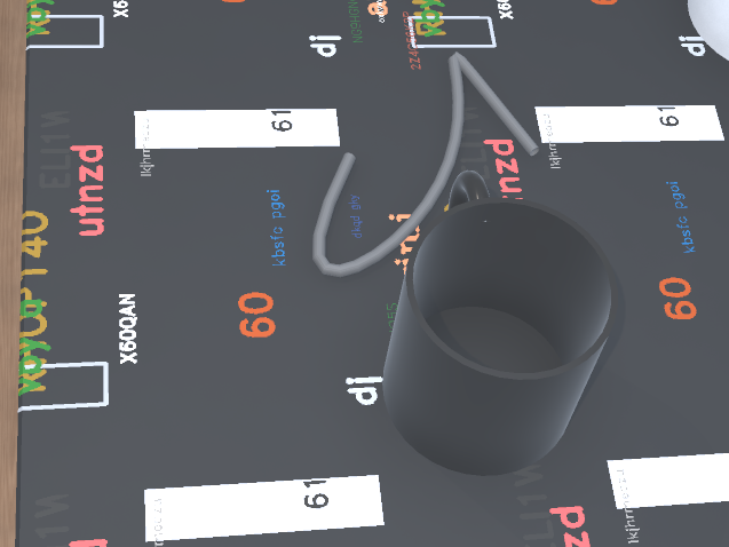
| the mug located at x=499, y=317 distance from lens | 73.1 cm |
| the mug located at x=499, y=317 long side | 12.8 cm |
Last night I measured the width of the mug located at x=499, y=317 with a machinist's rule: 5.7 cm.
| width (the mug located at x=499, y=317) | 5.7 cm |
